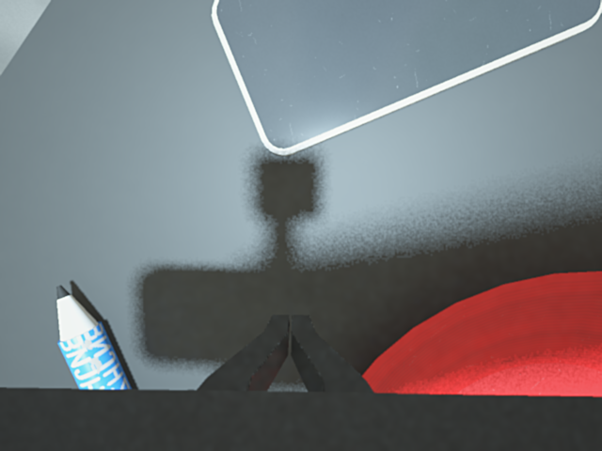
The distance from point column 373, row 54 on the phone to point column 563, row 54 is 8 centimeters.
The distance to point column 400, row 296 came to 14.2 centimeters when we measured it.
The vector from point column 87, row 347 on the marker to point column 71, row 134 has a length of 9.6 centimeters.
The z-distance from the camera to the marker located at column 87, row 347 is 13.5 centimeters.
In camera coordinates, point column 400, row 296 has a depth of 14.2 centimeters.
